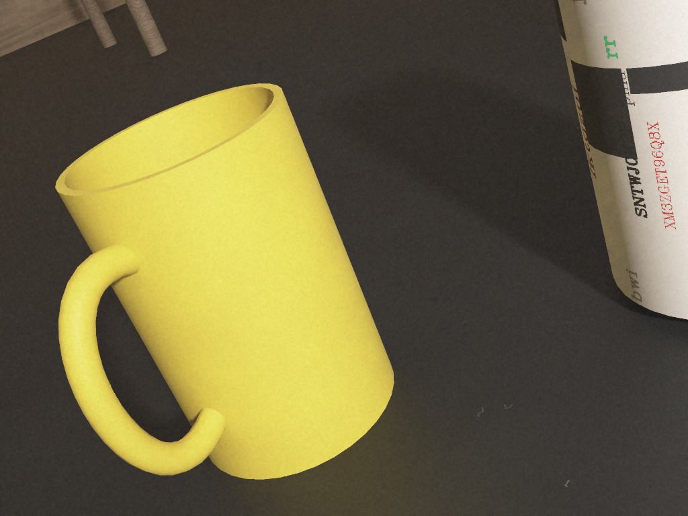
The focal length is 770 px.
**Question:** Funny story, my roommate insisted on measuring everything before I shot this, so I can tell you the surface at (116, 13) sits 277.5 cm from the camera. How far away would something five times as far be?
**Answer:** It works out to 1387.5 cm.

